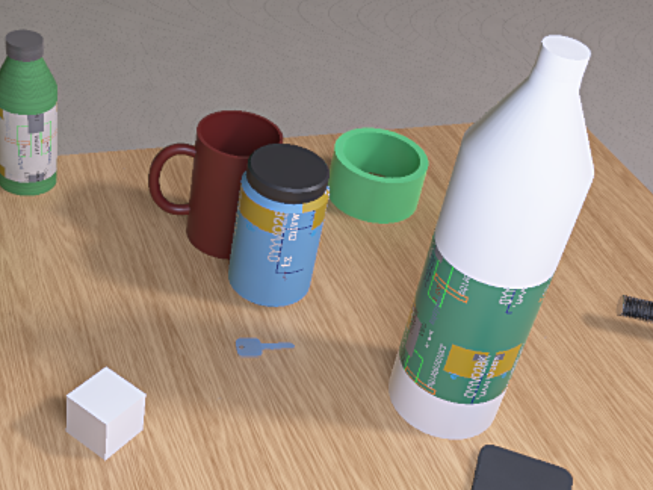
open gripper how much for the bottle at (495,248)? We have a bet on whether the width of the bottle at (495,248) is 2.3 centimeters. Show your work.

Distance ≈ 67.5 cm
Edge pixels: (438, 216), (560, 256)
Apparent span = √((560 - 438)² + (256 - 216)²) = 128 px
Focal length ≈ 1010 px
Actual span = distance × apparent span / focal length = 67.5 × 128 / 1010 = 8.6 cm
